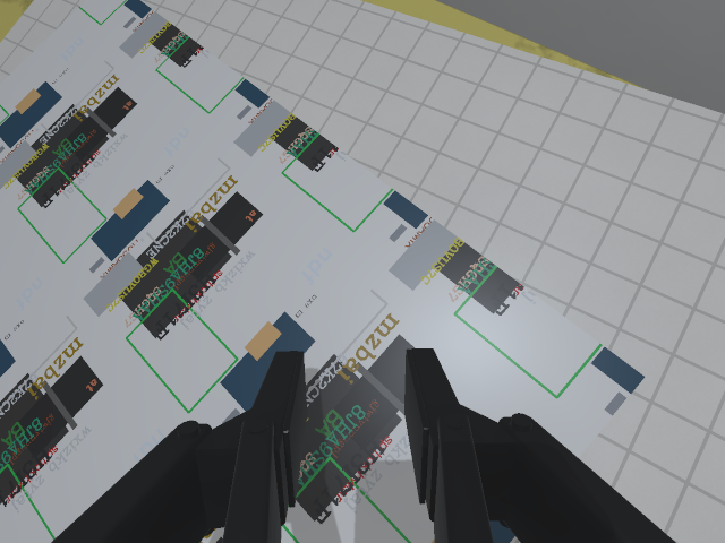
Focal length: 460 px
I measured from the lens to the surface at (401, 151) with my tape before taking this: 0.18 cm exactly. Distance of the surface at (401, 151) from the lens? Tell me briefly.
I think there's been a mix-up: it looks like 0.176 m, not 0.18 cm.
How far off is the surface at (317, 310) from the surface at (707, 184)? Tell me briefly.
Looks like 0.136 m.
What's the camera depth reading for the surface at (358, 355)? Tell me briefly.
About 0.157 m from the camera.
